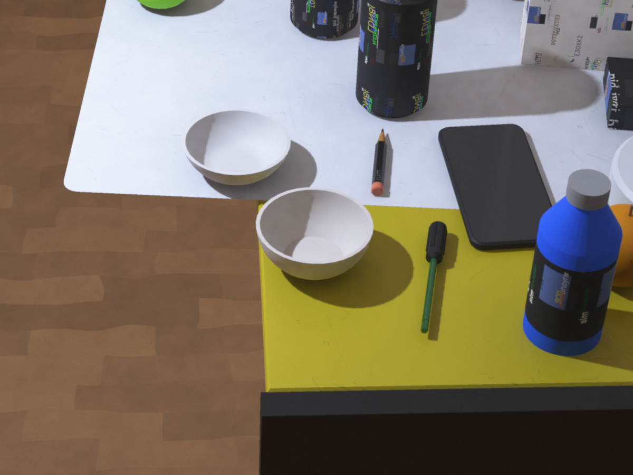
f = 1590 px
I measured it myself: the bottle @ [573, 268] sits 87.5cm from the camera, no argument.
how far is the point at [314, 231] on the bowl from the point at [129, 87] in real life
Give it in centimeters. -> 20cm
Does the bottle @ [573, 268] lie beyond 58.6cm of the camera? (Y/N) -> Y
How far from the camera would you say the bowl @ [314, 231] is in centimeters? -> That's 98.6cm.
